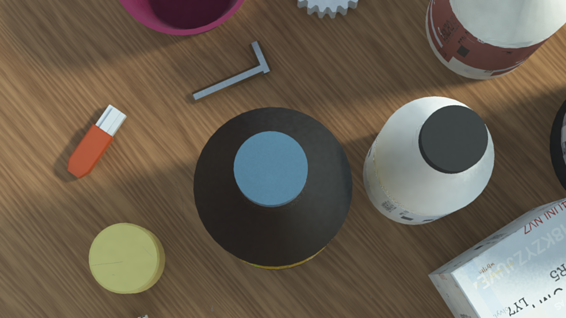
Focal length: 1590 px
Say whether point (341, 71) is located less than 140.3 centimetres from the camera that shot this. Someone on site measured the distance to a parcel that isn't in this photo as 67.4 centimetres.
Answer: Yes.
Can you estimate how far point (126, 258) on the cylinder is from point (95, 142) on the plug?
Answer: 7.9 centimetres.
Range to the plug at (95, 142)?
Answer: 93.3 centimetres.
